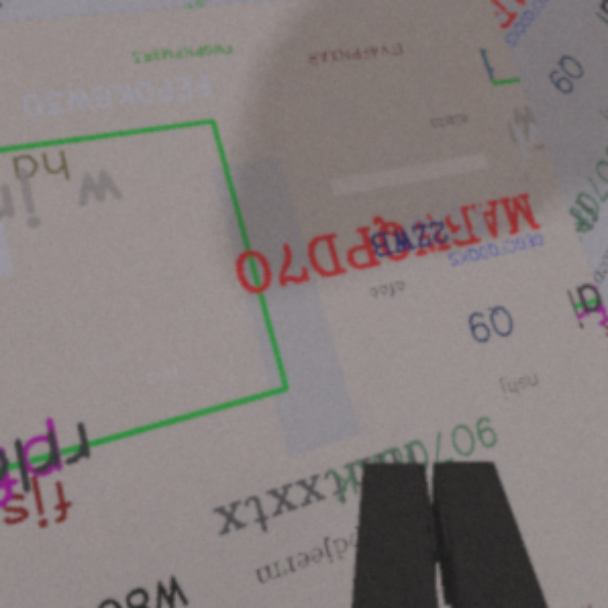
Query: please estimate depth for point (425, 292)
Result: 180 mm
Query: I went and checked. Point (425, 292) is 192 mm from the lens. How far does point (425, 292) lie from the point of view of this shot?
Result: 192 mm
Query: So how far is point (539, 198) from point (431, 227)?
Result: 36 mm
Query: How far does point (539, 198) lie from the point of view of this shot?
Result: 208 mm
